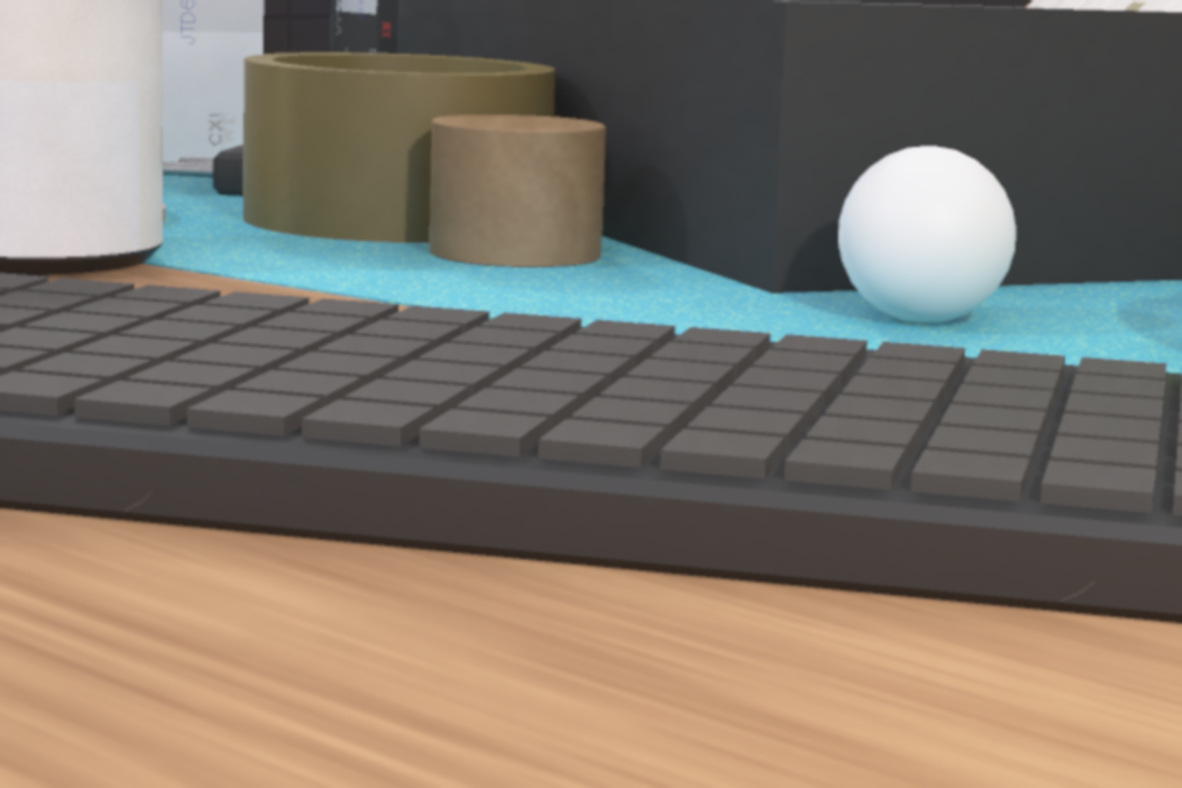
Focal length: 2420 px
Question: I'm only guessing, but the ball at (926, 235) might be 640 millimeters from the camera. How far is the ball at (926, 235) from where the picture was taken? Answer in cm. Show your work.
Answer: Real size ≈ 4.2 cm
Endpoints: (865, 297), (989, 172)
Size in the image = √((989 - 865)² + (297 - 172)²) = 176 px
Distance from the camera = focal length · real size / size in the image = 2420 · 4.2 / 176 = 57.8 cm
